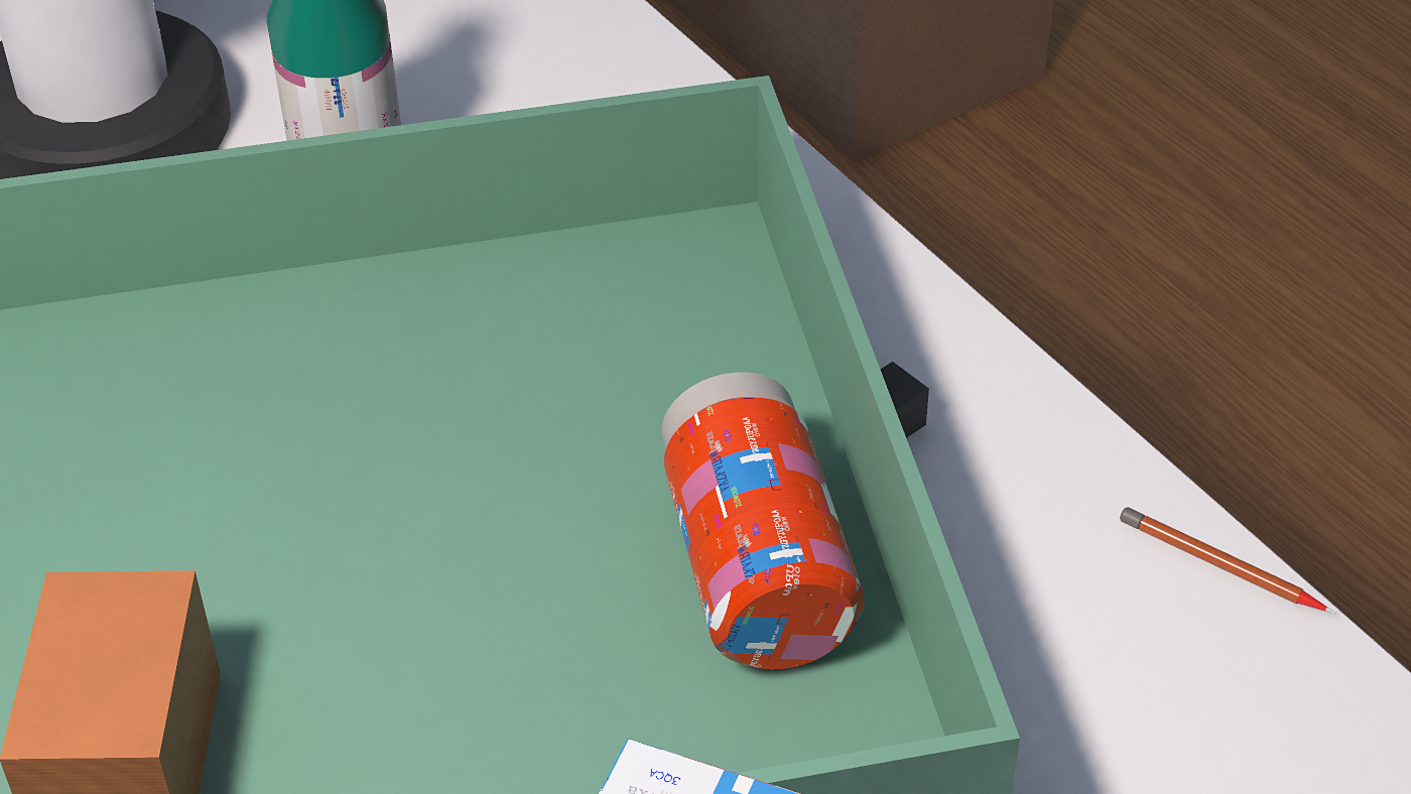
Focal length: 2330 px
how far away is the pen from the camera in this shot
0.986m
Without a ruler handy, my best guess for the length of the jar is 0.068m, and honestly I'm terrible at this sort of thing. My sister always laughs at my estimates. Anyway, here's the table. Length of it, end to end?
0.128m
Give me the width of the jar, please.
0.062m
